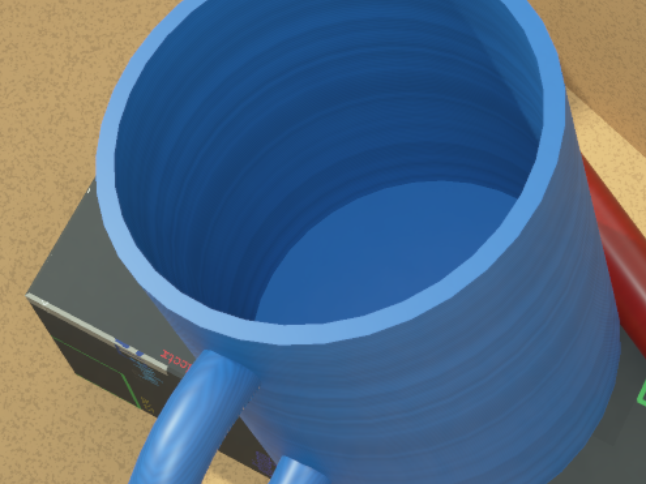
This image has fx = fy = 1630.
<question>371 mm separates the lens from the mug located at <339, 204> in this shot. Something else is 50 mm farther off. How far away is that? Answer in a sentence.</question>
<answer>That would be 421 mm.</answer>
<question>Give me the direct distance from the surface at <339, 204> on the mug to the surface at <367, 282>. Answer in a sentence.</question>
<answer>It comes to 21 mm.</answer>
